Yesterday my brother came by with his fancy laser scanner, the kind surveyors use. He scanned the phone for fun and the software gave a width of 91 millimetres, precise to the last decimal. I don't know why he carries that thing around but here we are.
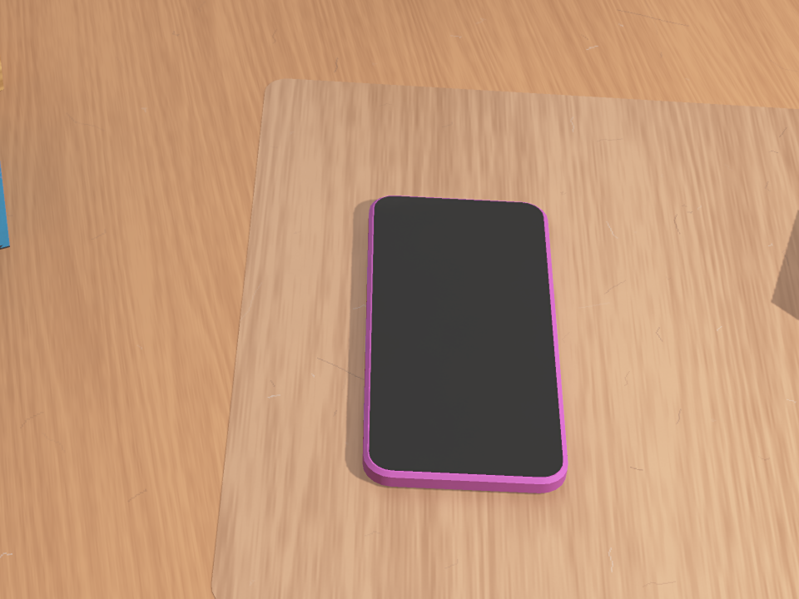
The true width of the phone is 91 millimetres.
